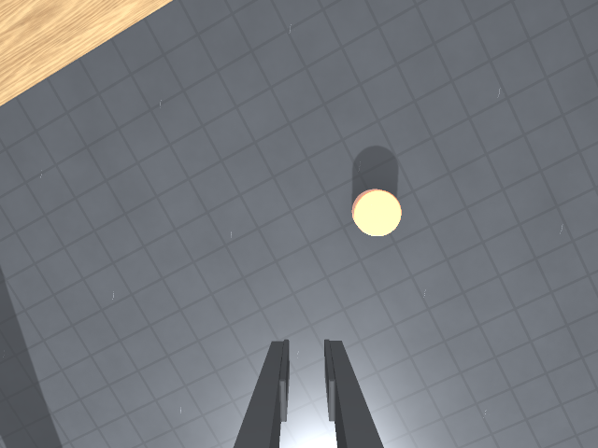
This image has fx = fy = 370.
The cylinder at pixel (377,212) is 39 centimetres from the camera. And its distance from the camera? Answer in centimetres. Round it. 39 centimetres
